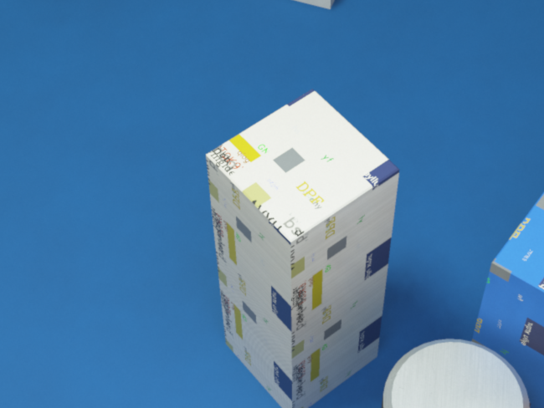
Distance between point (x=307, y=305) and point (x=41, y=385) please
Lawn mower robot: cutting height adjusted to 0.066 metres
Approx. 0.2 metres
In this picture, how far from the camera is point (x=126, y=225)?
Approx. 0.78 metres
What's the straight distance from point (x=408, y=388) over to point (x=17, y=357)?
Approx. 0.27 metres
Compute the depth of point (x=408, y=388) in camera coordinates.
Approx. 0.58 metres
